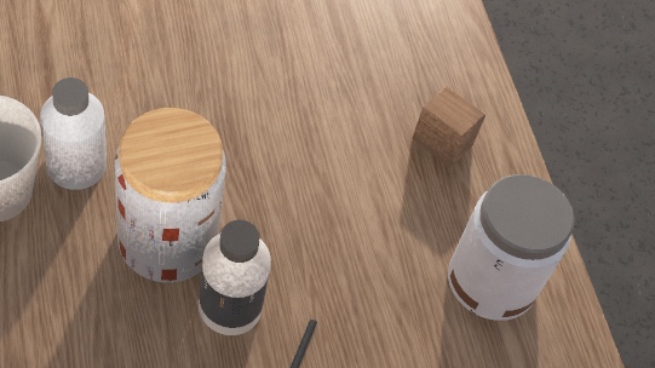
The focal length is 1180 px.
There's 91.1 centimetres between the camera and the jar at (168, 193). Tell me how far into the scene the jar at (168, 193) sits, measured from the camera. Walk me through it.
Distance ≈ 91.1 cm (given)
There's nothing to calculate: the depth is 91.1 cm.
